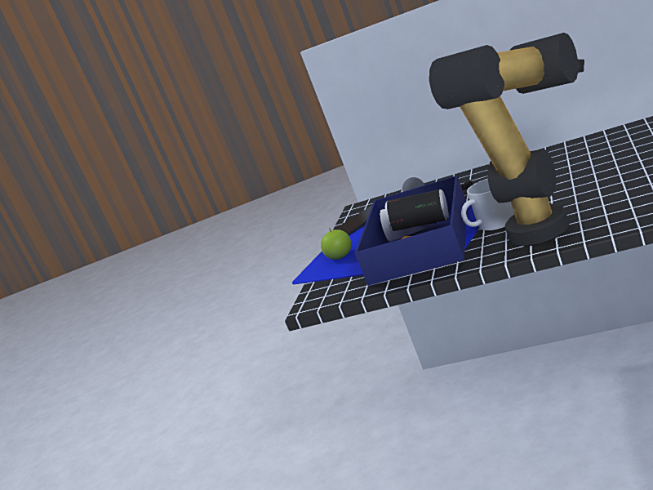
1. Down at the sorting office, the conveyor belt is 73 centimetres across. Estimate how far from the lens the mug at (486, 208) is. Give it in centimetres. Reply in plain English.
158 centimetres, roughly.
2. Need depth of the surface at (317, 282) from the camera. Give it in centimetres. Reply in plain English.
Maybe 171 centimetres.
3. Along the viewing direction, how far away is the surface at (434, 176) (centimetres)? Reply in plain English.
It's 223 centimetres away.
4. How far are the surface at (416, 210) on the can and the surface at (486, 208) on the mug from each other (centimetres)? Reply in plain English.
About 14 centimetres, straight-line.
